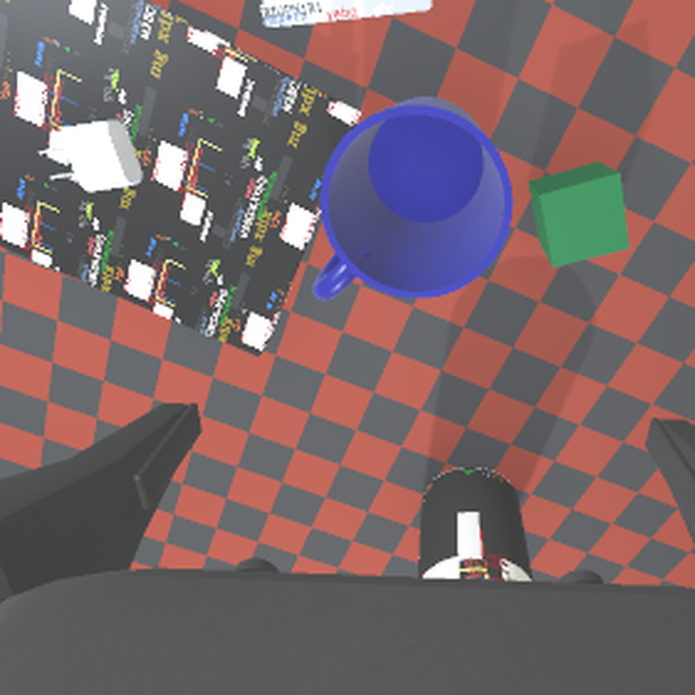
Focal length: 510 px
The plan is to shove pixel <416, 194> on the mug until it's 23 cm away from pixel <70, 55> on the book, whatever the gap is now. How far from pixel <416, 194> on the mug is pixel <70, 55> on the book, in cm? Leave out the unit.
18.7
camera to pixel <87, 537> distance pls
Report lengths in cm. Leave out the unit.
8.5
